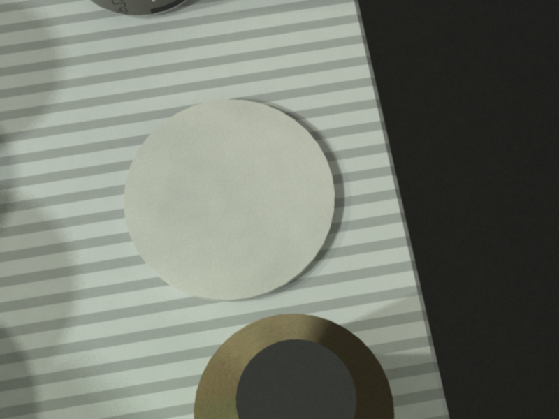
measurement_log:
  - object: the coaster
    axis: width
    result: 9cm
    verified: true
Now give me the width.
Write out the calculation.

Real span = 9.0 cm (given)
No estimate is needed, so the answer is 9.0 cm.
